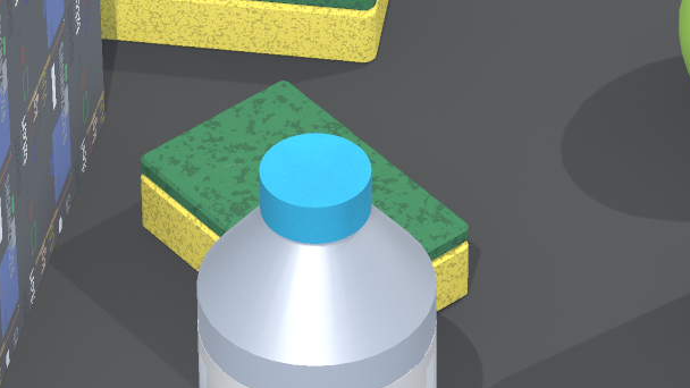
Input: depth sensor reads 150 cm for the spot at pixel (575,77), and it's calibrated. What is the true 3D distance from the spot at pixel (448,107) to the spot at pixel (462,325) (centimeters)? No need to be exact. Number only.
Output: 8
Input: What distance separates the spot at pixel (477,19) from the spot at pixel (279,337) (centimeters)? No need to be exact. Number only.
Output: 22
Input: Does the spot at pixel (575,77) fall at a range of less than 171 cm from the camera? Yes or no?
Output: yes
